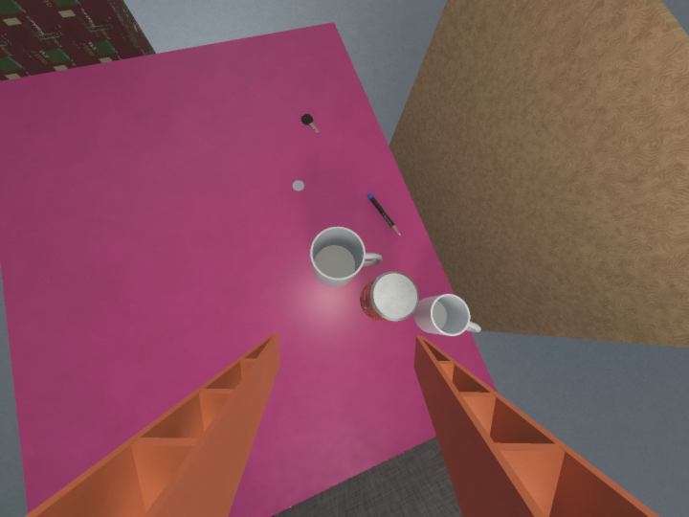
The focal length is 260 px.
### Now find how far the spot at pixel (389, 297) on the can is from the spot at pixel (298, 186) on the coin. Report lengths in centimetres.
The segment joining the spot at pixel (298, 186) on the coin and the spot at pixel (389, 297) on the can has a length of 29.6 centimeters.

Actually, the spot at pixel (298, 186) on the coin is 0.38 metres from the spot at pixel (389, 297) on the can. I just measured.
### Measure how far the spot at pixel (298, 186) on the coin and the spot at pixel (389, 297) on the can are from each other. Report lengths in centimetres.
From the spot at pixel (298, 186) on the coin to the spot at pixel (389, 297) on the can it is 38 centimeters.

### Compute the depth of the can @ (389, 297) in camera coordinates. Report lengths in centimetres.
In camera coordinates, the can @ (389, 297) has a depth of 48.6 centimeters.

